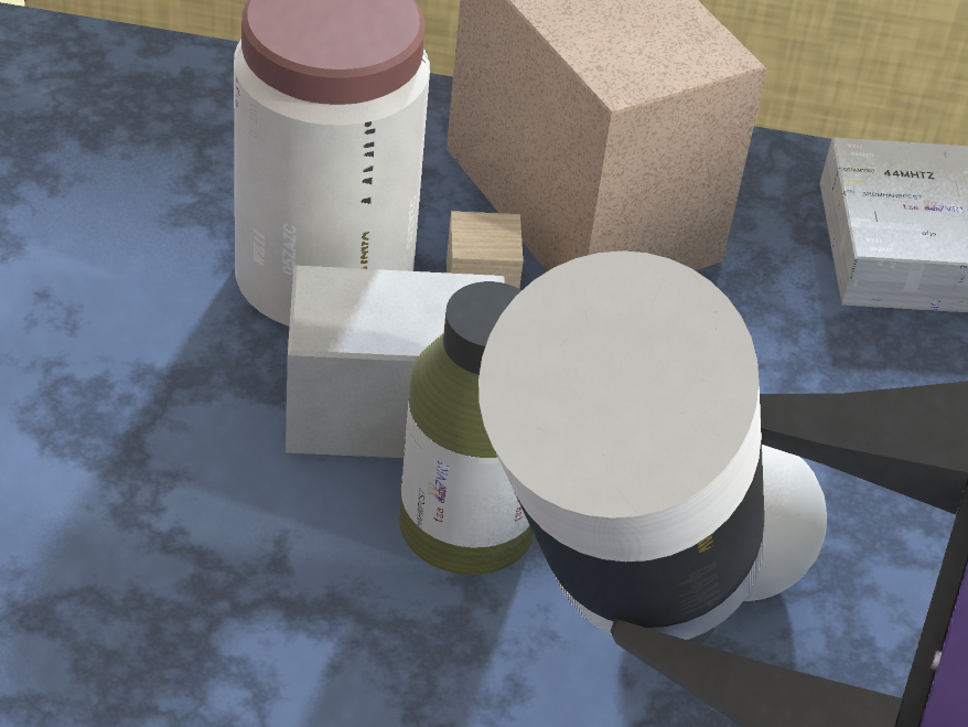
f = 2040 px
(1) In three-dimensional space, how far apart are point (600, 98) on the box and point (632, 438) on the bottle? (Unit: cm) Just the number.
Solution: 32.4
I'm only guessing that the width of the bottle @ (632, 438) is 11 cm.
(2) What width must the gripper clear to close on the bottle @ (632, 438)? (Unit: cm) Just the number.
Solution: 5.8
